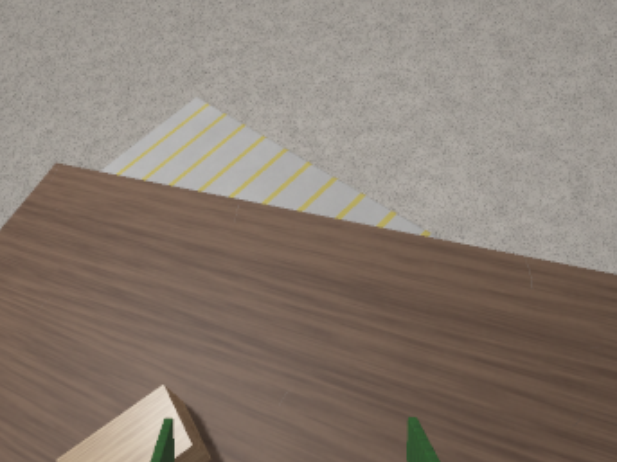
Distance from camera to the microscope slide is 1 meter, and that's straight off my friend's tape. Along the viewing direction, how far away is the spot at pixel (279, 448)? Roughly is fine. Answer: 0.28 meters
